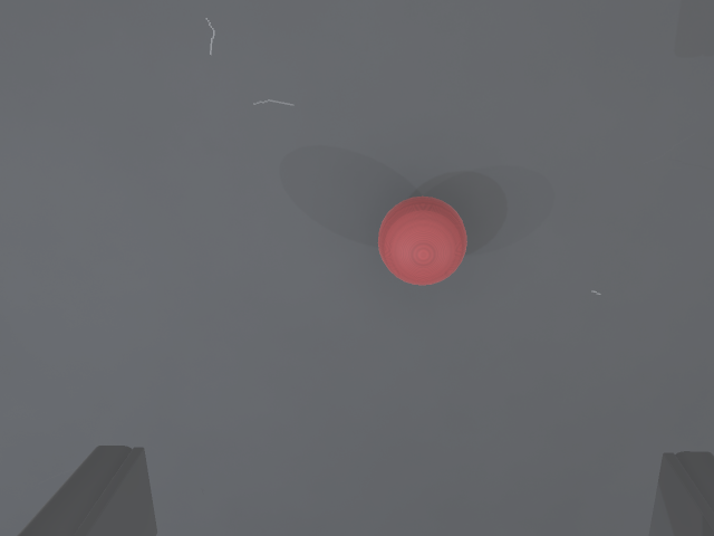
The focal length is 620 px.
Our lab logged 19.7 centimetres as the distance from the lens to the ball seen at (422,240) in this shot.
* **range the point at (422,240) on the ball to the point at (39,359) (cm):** 16.7
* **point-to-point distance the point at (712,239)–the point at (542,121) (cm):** 7.8
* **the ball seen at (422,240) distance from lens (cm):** 19.7
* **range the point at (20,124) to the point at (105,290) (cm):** 6.6
